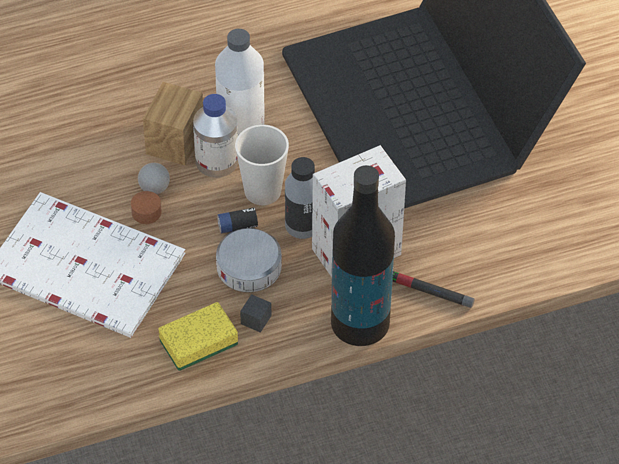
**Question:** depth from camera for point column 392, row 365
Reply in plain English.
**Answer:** Estimated at 3.69 m.

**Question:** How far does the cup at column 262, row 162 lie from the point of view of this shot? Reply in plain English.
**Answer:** 2.94 m or so.

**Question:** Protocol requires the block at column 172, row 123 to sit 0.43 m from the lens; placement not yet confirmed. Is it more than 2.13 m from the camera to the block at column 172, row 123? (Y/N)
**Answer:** Y

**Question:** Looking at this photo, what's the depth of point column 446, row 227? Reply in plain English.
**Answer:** Estimated at 2.91 m.

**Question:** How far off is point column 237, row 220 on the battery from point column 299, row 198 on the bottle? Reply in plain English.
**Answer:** The distance is about 0.1 m.

